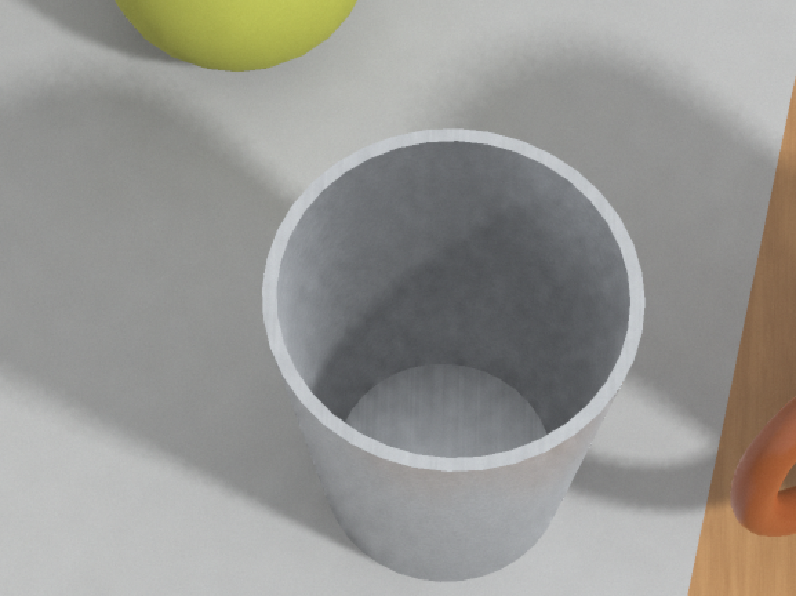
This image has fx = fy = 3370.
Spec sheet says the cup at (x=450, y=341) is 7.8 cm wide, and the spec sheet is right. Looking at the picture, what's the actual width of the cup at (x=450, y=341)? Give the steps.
Actual size = 7.8 cm (as stated)
So the width is 7.8 cm.
